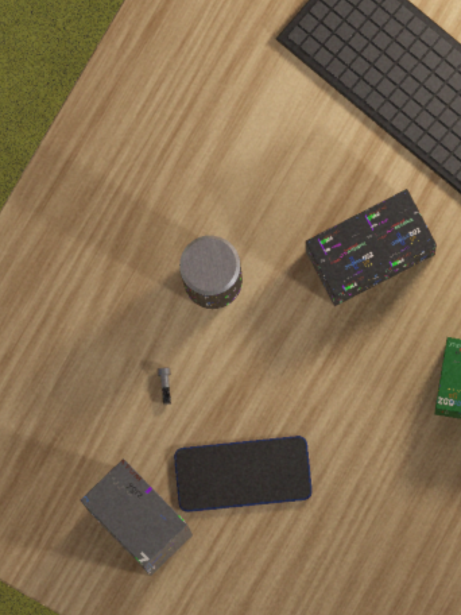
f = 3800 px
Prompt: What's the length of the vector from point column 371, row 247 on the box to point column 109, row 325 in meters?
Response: The Euclidean distance from point column 371, row 247 on the box to point column 109, row 325 measures 0.31 m.

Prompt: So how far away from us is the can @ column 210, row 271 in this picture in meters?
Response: Seen from the camera, the can @ column 210, row 271 lies at a depth of 4.14 m.

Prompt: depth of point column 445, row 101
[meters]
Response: Point column 445, row 101 is at a depth of 4.26 m.

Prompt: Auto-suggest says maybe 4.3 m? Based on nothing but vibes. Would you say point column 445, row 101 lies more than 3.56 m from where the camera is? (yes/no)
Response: yes

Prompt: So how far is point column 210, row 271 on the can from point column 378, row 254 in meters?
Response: Point column 210, row 271 on the can and point column 378, row 254 are 0.19 m apart.

